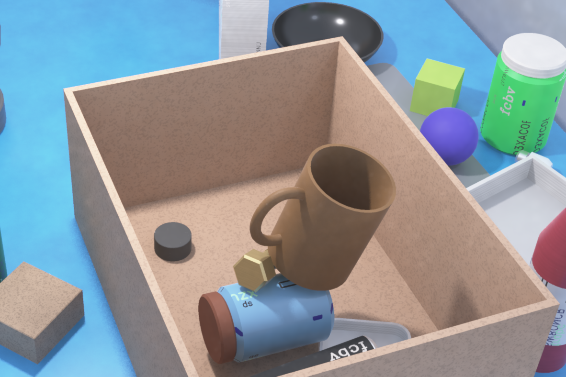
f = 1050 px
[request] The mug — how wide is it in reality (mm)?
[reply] I'd estimate 91 millimeters.
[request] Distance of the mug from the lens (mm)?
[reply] That's 881 millimeters.
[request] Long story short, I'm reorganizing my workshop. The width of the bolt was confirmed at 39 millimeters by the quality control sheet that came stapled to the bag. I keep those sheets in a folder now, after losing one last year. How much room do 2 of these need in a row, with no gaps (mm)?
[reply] That would be 78 millimeters.
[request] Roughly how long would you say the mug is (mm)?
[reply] It's 135 millimeters long.
